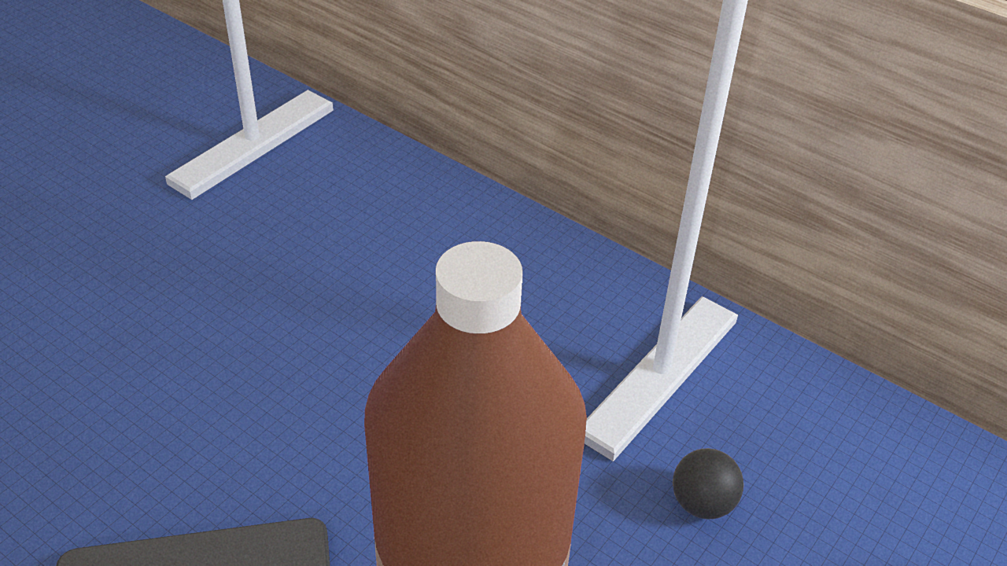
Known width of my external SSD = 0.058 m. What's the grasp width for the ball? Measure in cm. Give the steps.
Depth: about 65.9 cm
Edges: (673, 483), (743, 483)
Size in the image = 743 - 673 = 70 px
Focal length: about 1100 px
Physical size = depth * size in the image / focal length = 65.9 * 70 / 1100 = 4.2 cm
